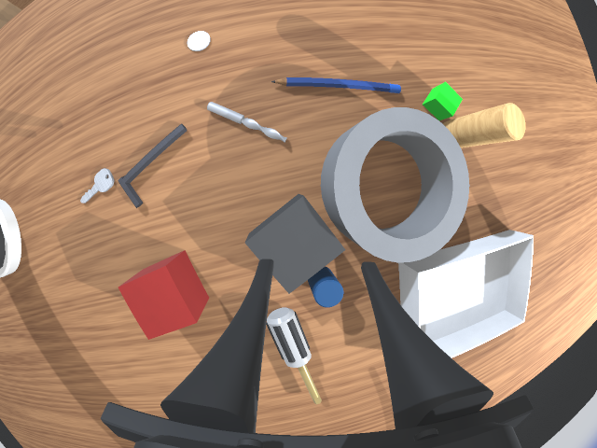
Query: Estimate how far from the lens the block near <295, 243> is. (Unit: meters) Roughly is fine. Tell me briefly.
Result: Roughly 0.19 m.
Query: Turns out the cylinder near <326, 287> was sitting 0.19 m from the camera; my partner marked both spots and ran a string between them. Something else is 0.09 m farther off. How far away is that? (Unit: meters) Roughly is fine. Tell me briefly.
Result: Going by the figure you gave, it's 0.28 m.
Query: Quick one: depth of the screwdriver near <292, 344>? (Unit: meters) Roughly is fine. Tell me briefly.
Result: 0.21 m.
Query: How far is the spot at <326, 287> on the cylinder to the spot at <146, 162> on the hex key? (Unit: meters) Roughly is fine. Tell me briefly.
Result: I get 0.17 m.
